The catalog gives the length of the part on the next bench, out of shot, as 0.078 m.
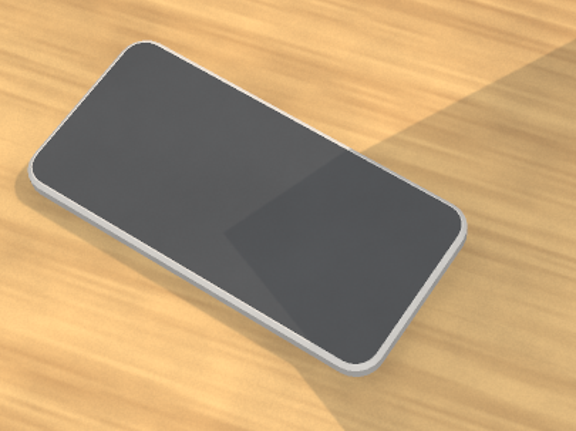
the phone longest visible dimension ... 0.153 m
